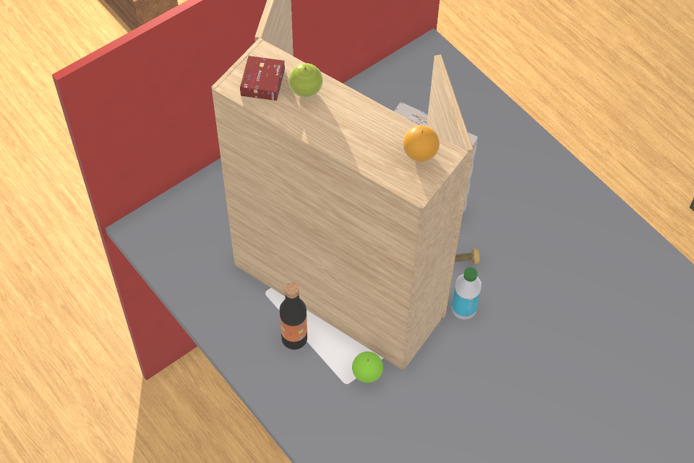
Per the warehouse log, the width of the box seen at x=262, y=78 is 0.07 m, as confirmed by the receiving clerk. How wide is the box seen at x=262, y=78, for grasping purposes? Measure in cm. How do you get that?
Actual size = 7.0 cm (your figure)
So the width is 7.0 cm.
